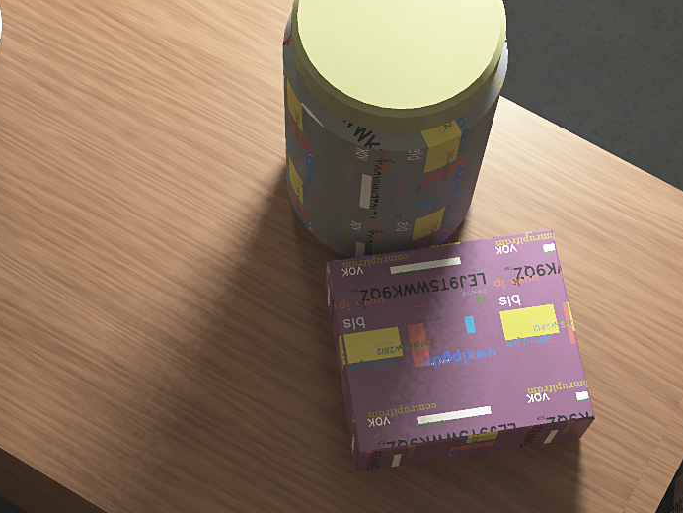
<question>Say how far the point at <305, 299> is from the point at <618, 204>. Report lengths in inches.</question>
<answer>5.2</answer>
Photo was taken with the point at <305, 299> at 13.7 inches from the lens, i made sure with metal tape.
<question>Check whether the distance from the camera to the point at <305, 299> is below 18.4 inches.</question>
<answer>Yes</answer>
